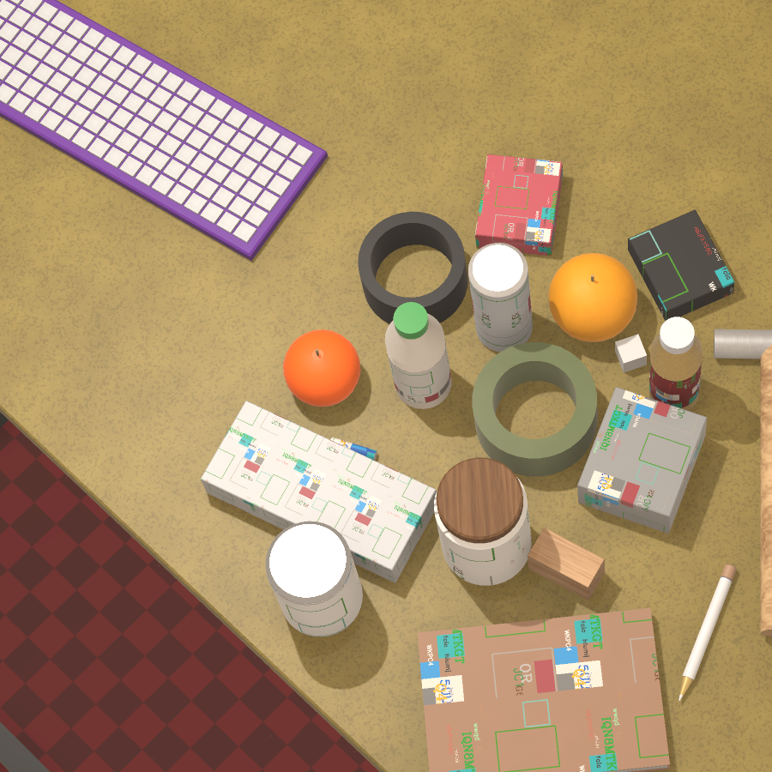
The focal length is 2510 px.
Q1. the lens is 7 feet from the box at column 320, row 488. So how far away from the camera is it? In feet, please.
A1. 7 feet, as you mentioned.

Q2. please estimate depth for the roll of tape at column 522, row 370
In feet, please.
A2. That's 7 feet.

